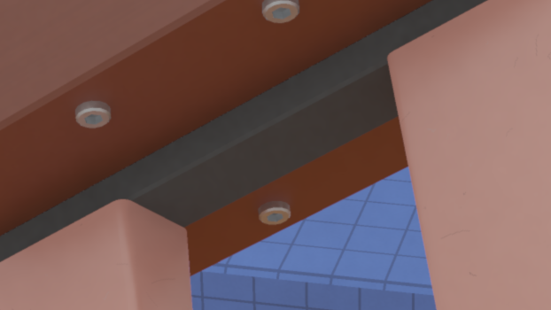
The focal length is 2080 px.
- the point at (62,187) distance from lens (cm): 31.1
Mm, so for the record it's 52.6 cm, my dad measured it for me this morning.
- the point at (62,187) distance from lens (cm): 52.6
